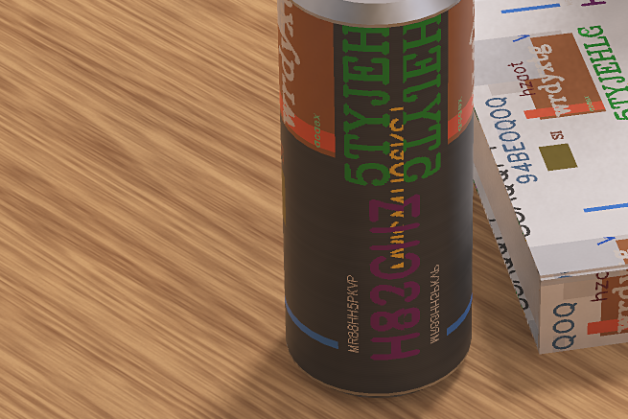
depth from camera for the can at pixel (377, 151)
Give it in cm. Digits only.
108.8
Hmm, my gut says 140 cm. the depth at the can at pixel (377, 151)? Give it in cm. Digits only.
108.8
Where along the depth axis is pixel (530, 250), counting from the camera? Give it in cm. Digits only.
115.3
